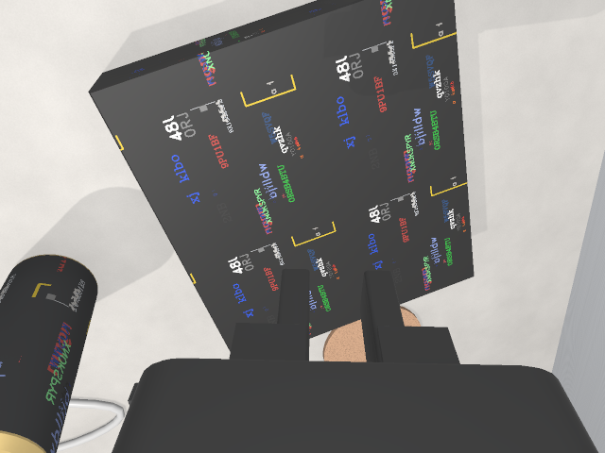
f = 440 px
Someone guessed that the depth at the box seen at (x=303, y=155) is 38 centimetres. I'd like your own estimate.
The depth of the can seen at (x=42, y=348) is 22 centimetres.
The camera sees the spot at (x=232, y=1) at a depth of 23 centimetres.
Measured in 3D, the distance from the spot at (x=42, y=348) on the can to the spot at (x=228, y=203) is 12 centimetres.
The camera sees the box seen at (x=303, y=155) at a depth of 24 centimetres.
